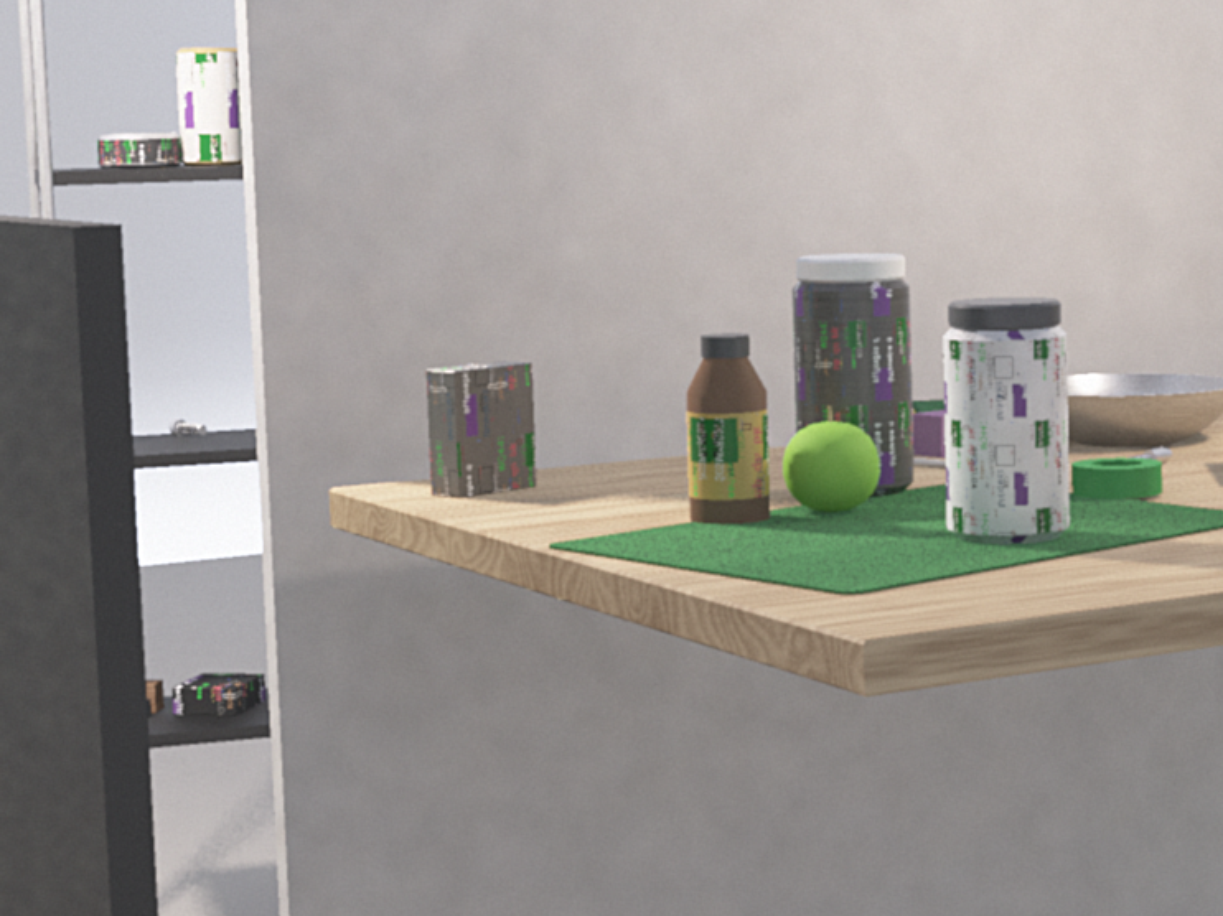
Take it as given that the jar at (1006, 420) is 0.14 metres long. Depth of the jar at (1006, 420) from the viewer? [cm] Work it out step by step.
Actual size ~ 14.0 cm (as stated)
Edges: (1004, 297), (1009, 542)
Size in the image = sqrt((1009 - 1004)**2 + (542 - 297)**2) = 245 px
Focal length ~ 2880 px
Depth = focal length * actual size / size in the image = 2880 * 14.0 / 245 = 164.6 cm
